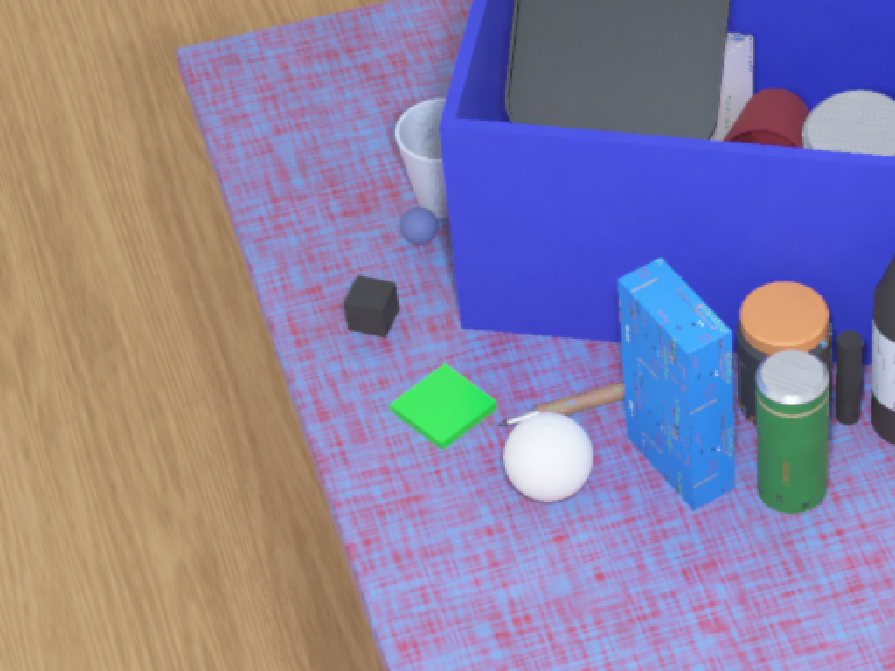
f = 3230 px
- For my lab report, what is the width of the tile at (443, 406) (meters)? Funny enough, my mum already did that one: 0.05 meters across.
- 0.05 meters.
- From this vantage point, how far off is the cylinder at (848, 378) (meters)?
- Approx. 2.15 meters.
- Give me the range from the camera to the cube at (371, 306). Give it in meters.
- Approx. 2.21 meters.
